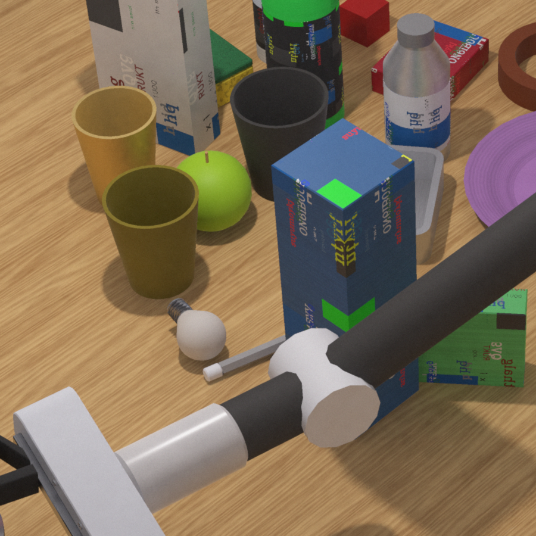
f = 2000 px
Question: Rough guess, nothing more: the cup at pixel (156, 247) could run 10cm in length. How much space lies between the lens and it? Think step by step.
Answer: Real size ≈ 10.3 cm
Opposite edges: (144, 296), (152, 165)
Apparent size = √((152 − 144)² + (296 − 165)²) = 131 px
Depth = focal length × real size ÷ apparent size = 2000 × 10.3 ÷ 131 = 157.3 cm
